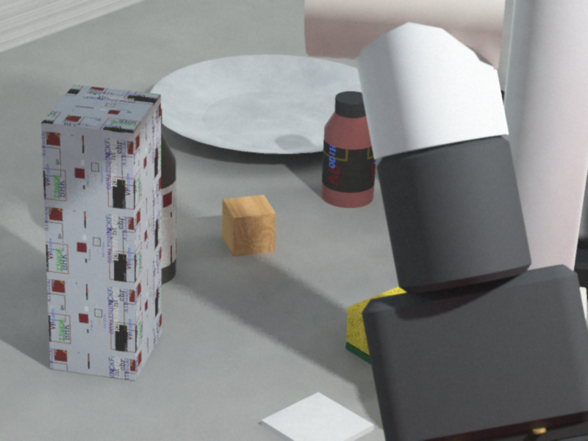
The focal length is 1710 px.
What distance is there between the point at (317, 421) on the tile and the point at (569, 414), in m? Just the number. 0.537
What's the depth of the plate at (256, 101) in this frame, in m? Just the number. 1.706
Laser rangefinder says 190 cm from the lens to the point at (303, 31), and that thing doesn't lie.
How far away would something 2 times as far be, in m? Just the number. 3.8
